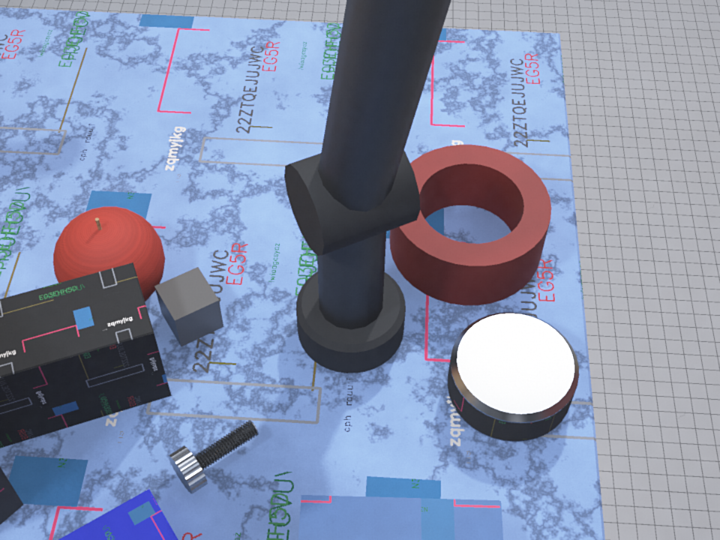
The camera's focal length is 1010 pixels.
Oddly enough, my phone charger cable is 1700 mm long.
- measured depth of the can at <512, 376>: 661 mm
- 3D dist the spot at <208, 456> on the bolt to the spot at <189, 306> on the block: 108 mm
